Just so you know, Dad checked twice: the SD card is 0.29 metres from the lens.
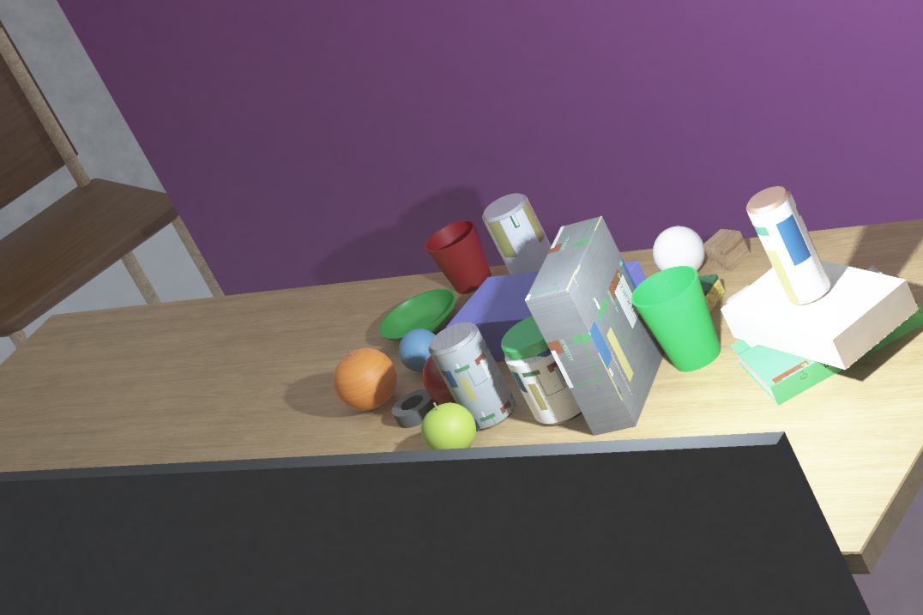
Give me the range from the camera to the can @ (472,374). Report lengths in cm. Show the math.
True size ≈ 6.5 cm
Endpoints: (449, 388), (496, 363)
Size in pixels = √((496 - 449)² + (388 - 363)²) = 53 px
Focal length ≈ 2490 px
Distance = focal length · true size / size in pixels = 2490 · 6.5 / 53 = 305.4 cm
